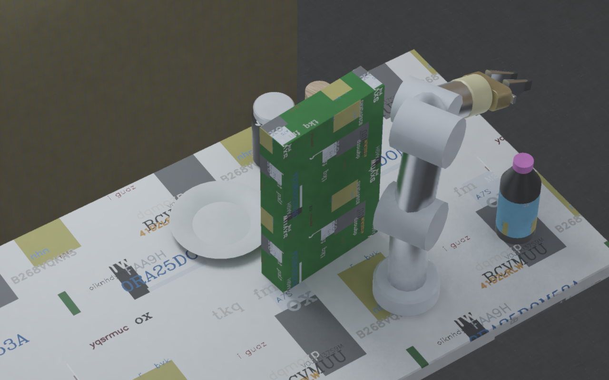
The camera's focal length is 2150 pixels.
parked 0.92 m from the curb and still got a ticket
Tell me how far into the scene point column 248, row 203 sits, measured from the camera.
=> The camera is 3.27 m from point column 248, row 203.
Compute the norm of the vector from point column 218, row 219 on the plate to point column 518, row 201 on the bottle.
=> Around 0.46 m, point to point.
